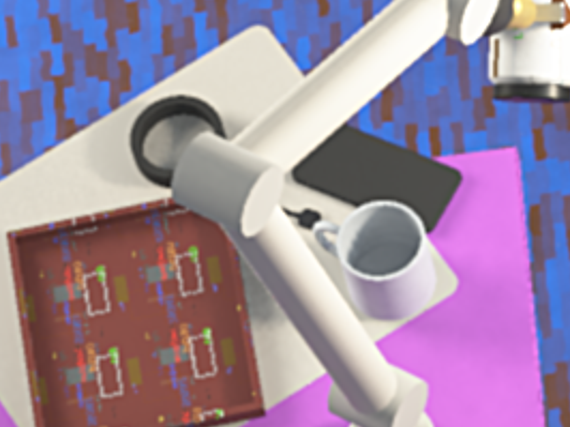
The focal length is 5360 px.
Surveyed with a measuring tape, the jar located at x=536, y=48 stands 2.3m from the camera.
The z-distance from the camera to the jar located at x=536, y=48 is 2.3m.
